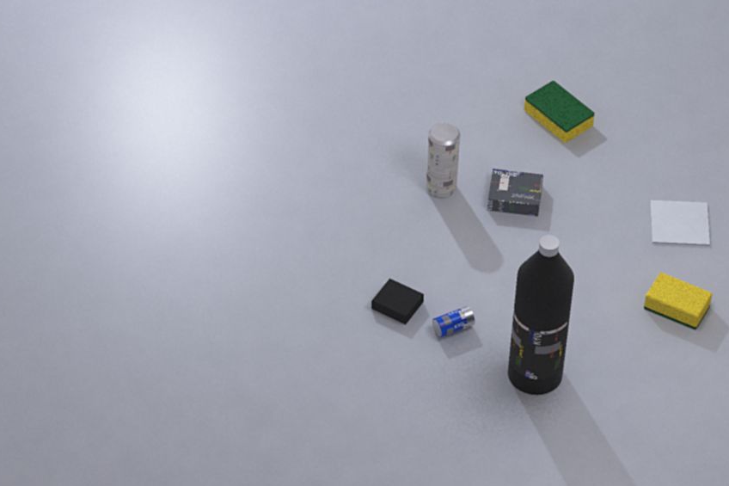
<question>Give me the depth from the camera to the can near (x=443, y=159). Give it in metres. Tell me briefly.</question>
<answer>The scene depth at the can near (x=443, y=159) is 4.38 m.</answer>
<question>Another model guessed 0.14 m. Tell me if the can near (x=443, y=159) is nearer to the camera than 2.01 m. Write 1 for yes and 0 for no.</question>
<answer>0</answer>
